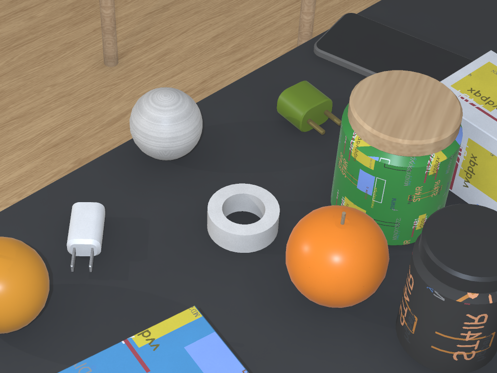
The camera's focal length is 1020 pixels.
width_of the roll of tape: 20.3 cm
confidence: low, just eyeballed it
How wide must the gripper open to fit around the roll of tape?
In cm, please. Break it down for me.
Depth ~ 75.0 cm
Edge pixels: (207, 216), (278, 219)
Apparent size = sqrt((278 - 207)**2 + (219 - 216)**2) = 71 px
Actual size = depth * apparent size / focal length = 75.0 * 71 / 1020 = 5.2 cm
